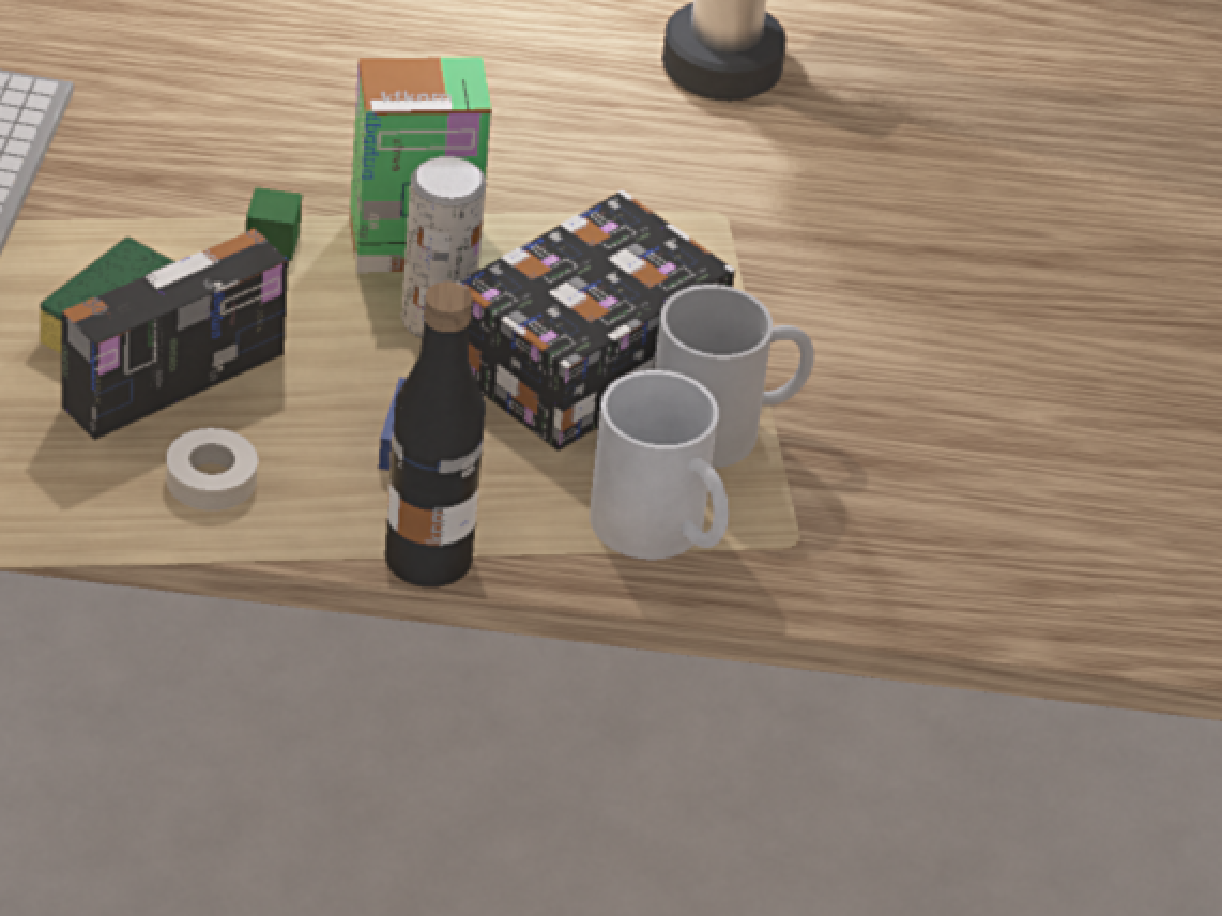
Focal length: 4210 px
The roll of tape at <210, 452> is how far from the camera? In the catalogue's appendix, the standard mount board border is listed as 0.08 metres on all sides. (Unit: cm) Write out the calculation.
Physical size ≈ 6.0 cm
Endpoints: (167, 469), (255, 469)
Size in the image = 255 - 167 = 88 px
Depth = focal length * physical size / size in the image = 4210 * 6.0 / 88 = 287.0 cm
